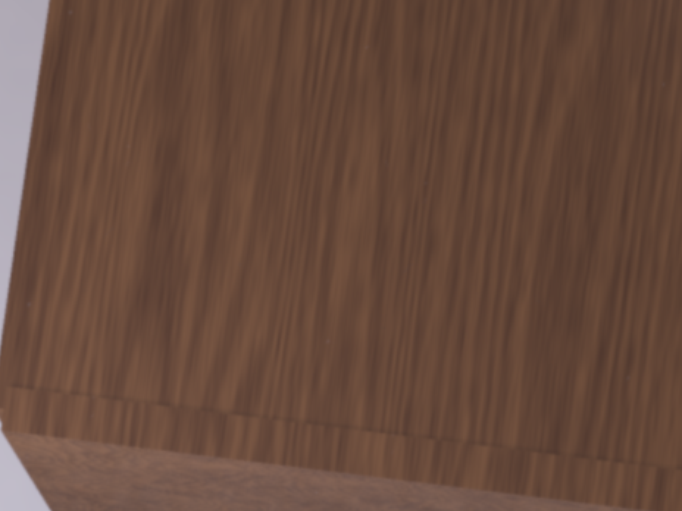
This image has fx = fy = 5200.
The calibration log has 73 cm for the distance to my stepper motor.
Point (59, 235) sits 146 cm from the camera.
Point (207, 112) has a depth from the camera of 146 cm.
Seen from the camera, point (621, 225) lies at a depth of 146 cm.
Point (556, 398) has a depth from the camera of 145 cm.
